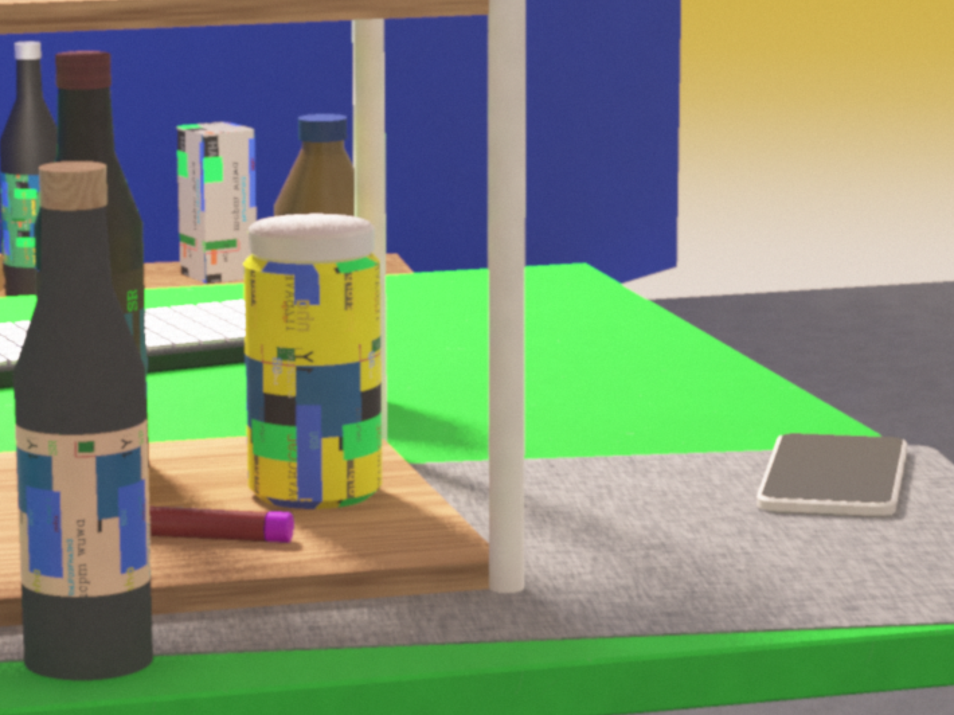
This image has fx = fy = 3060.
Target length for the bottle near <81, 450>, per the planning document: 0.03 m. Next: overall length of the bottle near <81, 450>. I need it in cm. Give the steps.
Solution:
Distance from the camera ≈ 137.2 cm
Opposite edges: (72, 161), (89, 678)
Apparent span = √((89 − 72)² + (678 − 161)²) = 517 px
Physical span = distance from the camera × apparent span / focal length = 137.2 × 517 / 3060 = 23.2 cm
